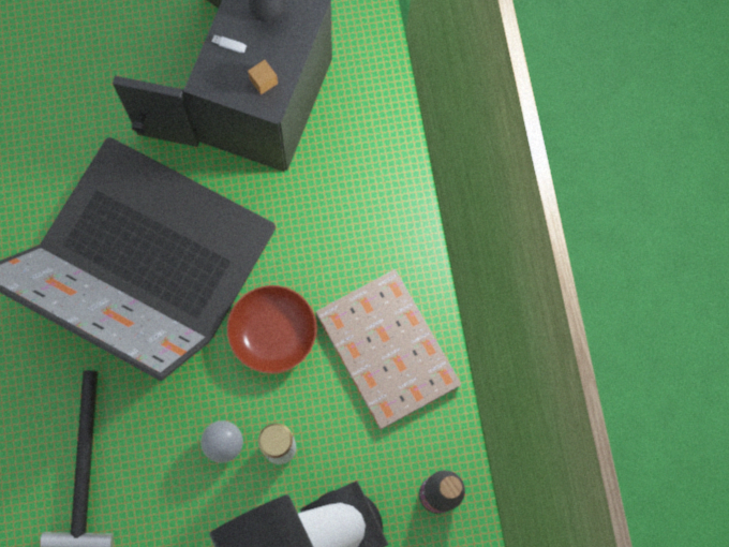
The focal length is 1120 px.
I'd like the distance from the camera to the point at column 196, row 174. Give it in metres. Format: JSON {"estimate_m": 1.92}
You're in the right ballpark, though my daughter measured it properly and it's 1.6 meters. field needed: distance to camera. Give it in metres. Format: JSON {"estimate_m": 1.6}
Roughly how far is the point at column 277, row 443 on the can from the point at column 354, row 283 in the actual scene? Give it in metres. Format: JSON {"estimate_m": 0.28}
